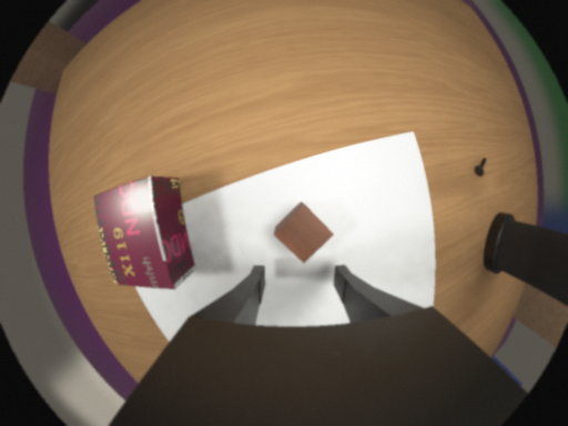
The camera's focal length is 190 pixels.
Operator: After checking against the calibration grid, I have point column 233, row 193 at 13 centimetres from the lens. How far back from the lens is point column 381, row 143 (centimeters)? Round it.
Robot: 12 centimetres
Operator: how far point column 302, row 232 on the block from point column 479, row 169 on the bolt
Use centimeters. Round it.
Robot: 20 centimetres
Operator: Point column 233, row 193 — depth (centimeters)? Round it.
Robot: 13 centimetres
